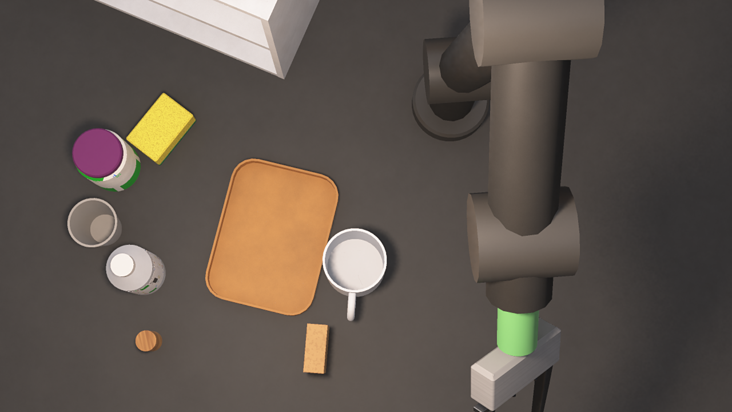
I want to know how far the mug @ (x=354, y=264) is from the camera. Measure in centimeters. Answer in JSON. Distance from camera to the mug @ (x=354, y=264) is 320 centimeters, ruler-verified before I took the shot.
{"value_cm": 320}

